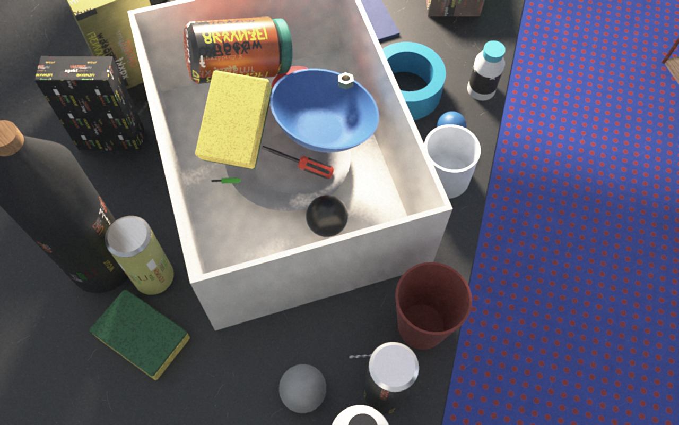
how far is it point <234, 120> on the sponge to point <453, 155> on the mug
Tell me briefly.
Looks like 33.7 centimetres.
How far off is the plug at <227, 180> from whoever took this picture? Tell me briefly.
The depth is 91.4 centimetres.
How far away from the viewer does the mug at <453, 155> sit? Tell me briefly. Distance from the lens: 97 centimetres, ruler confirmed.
It's 97 centimetres, as stated.
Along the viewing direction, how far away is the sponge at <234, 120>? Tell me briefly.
Depth: 81.4 centimetres.
